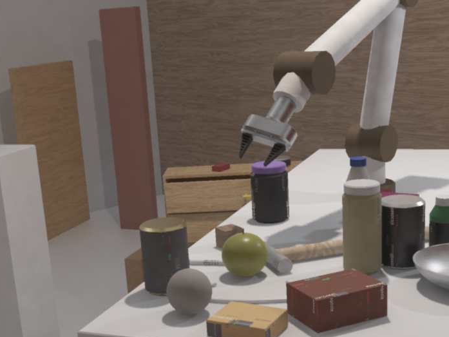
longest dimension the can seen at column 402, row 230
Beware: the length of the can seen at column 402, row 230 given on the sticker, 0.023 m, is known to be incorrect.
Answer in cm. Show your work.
Distance from the camera: about 120.2 cm
Edge pixels: (403, 194), (403, 269)
Apparent size = 269 - 194 = 75 px
Focal length: about 740 px
Real size = distance from the camera * apparent size / focal length = 120.2 * 75 / 740 = 12.2 cm
